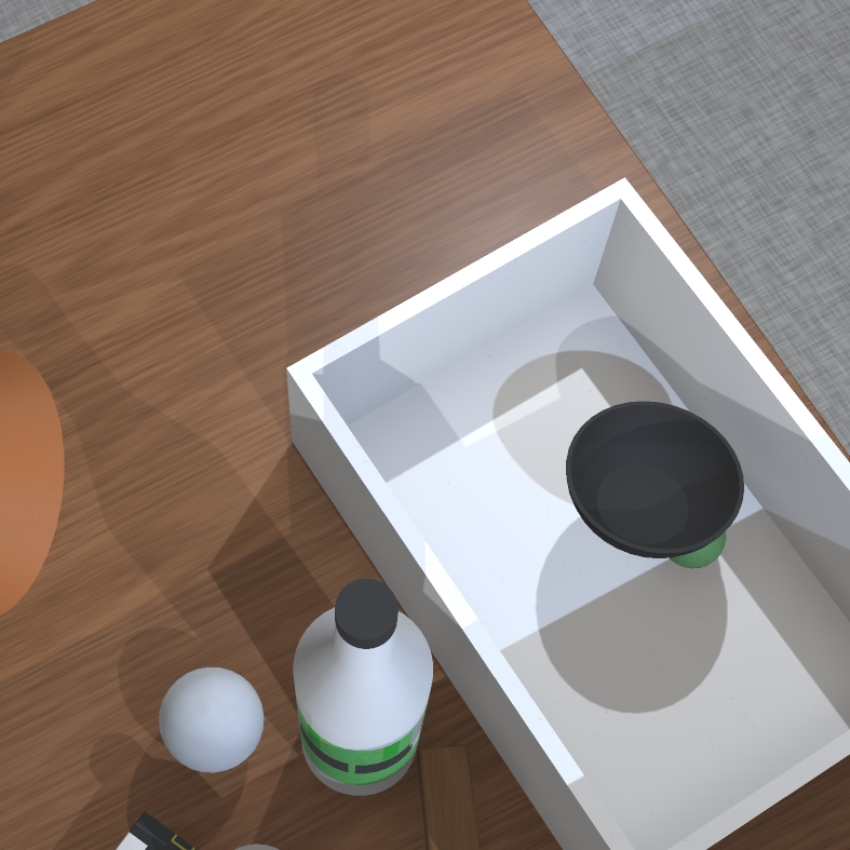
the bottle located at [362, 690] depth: 31.1 inches
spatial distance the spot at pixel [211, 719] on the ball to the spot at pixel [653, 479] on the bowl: 13.2 inches
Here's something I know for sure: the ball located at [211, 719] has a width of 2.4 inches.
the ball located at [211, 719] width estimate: 2.4 inches
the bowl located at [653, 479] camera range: 38.1 inches
